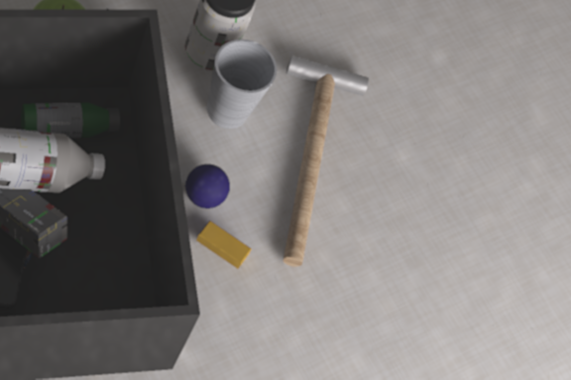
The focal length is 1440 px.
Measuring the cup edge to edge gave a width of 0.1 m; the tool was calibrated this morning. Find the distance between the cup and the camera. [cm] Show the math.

True size ≈ 10.0 cm, as given
Edges: (209, 117), (261, 44)
Apparent size = √((261 − 209)² + (117 − 44)²) = 90 px
Distance = focal length × true size ÷ apparent size = 1440 × 10.0 ÷ 90 = 160.0 cm
